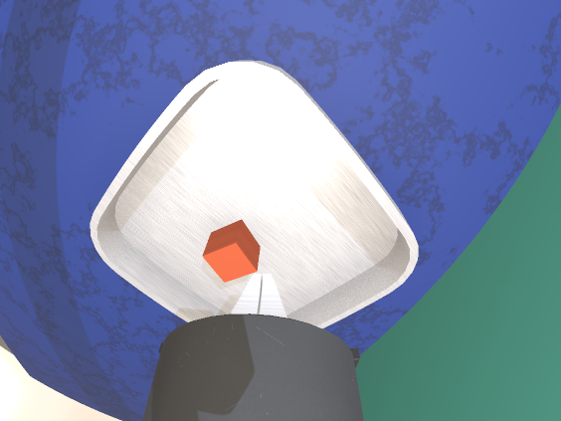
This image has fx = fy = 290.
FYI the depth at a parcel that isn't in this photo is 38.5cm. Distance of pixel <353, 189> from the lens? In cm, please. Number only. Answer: 19.6
